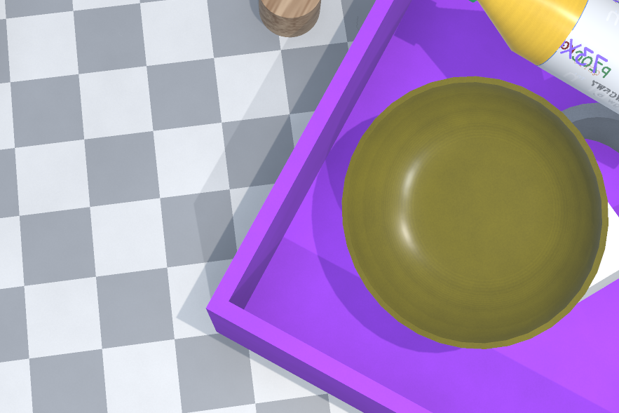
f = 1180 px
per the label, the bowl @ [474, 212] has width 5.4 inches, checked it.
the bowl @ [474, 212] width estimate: 5.4 inches
